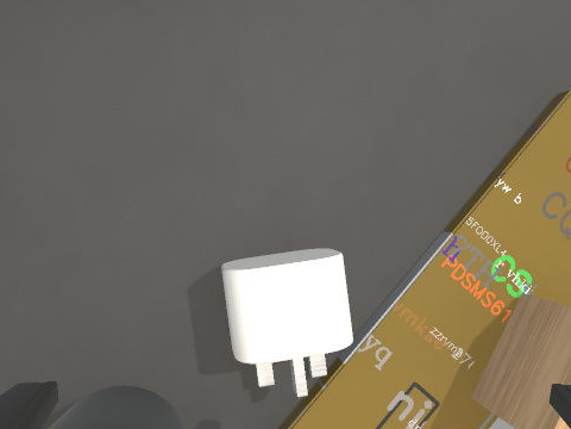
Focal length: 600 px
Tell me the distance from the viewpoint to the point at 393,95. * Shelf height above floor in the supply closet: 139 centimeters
about 25.8 centimeters
